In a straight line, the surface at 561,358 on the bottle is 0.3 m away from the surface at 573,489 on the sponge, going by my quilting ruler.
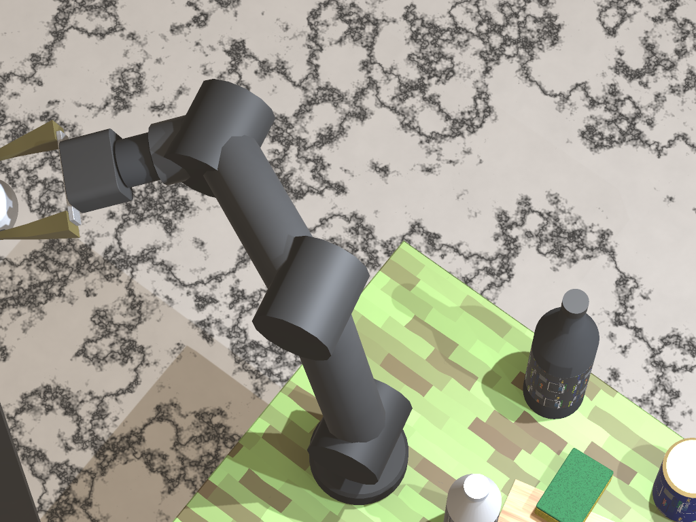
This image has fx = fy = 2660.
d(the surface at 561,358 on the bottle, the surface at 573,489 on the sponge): 0.3 m
